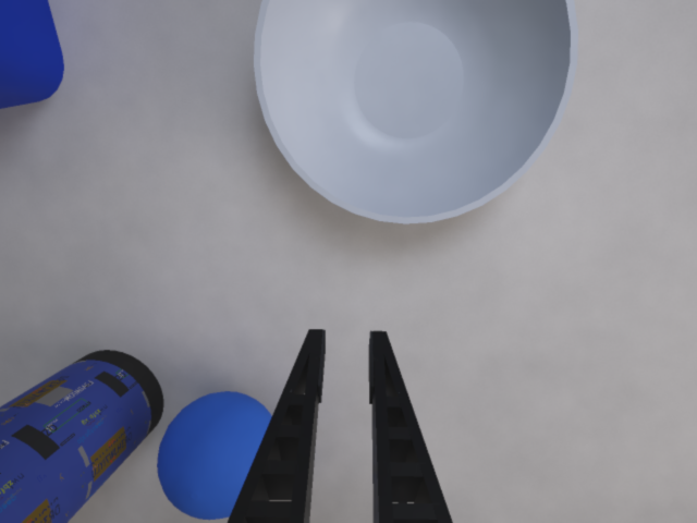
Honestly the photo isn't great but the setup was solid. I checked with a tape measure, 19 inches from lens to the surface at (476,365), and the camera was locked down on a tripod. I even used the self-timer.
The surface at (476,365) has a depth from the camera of 19 inches.
